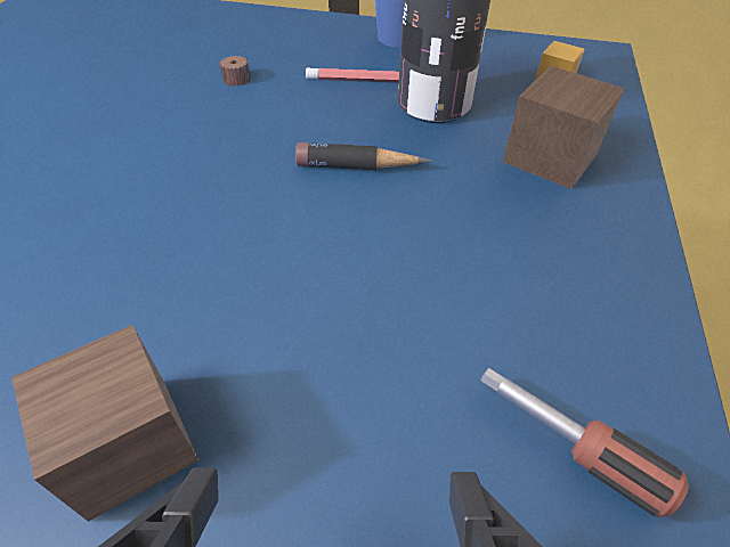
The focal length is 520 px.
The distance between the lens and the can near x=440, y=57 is 400 mm.
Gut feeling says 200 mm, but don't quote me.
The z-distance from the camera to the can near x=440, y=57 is 400 mm.
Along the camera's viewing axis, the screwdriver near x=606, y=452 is 231 mm out.
